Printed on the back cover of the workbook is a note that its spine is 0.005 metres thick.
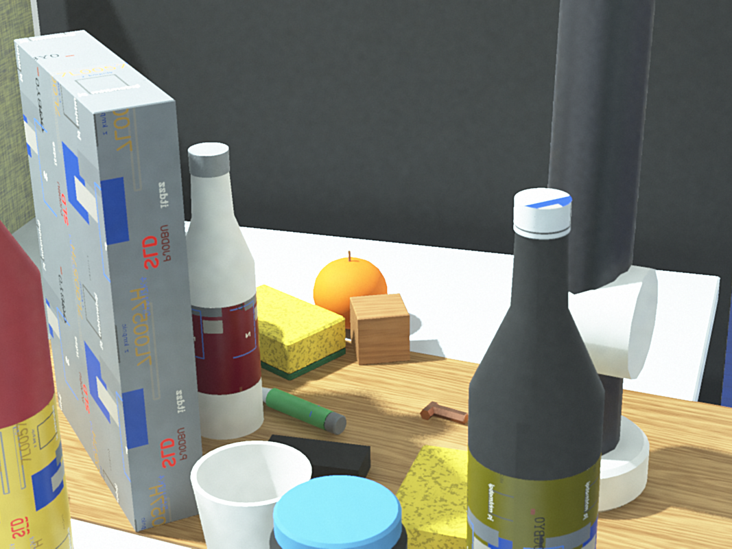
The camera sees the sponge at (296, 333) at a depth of 1.202 metres.
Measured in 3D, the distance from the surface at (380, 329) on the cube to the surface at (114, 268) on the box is 0.347 metres.
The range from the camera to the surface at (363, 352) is 1.22 metres.
